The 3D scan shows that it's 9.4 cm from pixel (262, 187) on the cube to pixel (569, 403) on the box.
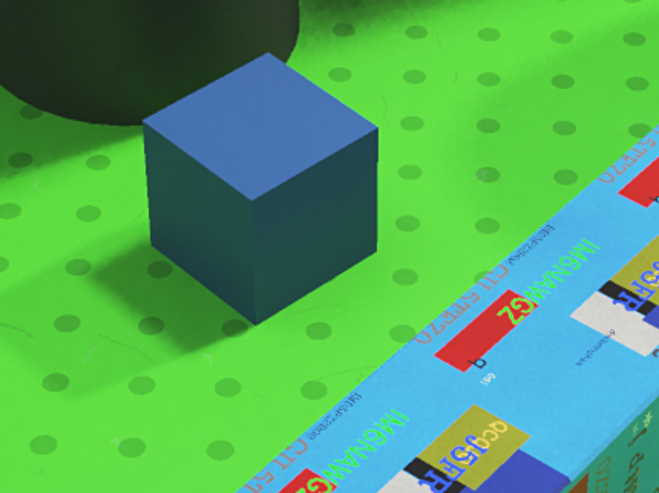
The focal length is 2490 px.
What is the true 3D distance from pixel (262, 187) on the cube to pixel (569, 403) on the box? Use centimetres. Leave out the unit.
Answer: 9.4
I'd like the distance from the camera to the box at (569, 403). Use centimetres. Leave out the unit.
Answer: 46.4
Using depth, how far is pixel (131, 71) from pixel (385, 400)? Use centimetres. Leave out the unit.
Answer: 15.1
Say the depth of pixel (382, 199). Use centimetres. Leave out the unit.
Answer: 57.7
